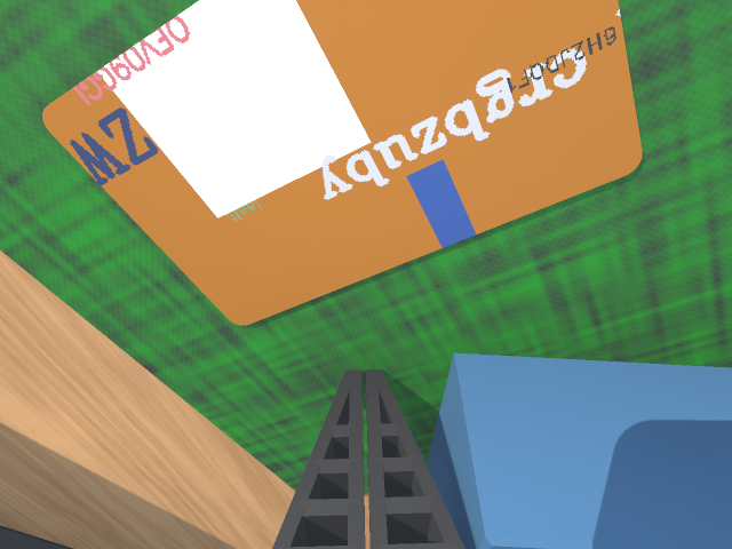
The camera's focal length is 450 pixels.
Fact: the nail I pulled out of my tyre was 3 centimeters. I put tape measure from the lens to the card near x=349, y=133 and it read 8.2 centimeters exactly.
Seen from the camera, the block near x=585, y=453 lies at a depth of 9.5 centimeters.
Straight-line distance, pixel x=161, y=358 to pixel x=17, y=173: 5.6 centimeters.
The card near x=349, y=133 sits 8.2 centimeters from the camera.
